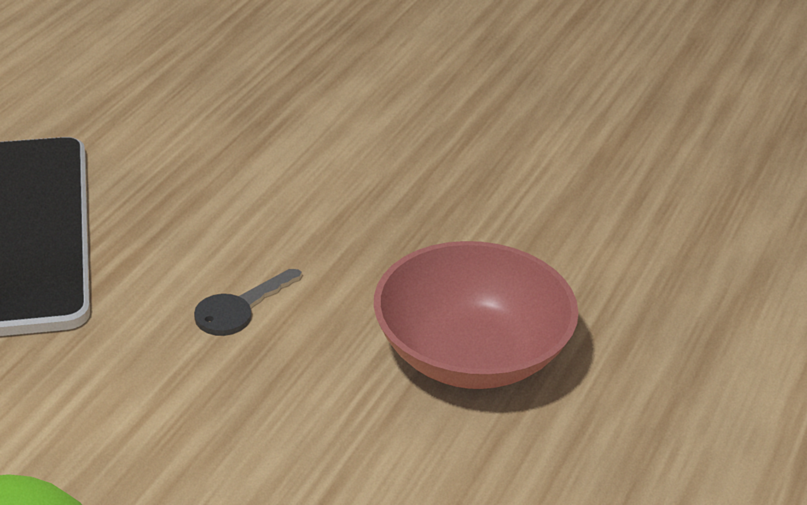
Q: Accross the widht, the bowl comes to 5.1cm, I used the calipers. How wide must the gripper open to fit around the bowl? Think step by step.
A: Actual size = 5.1 cm (given)
There's nothing to calculate: the width is 5.1 cm.
